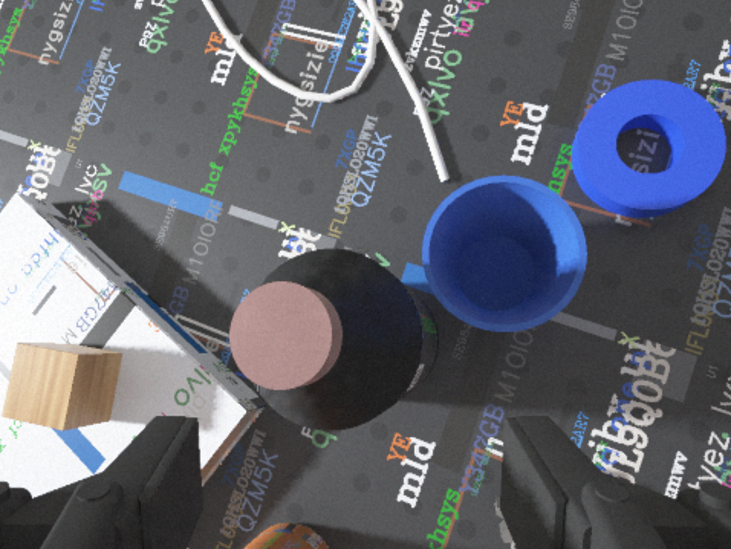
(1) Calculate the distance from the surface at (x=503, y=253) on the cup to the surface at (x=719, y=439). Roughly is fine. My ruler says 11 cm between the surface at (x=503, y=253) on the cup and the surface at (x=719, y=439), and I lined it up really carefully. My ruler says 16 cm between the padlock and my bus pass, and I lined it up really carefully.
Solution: 11 cm.
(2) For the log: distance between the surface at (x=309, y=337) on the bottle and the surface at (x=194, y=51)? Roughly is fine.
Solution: About 23 cm.
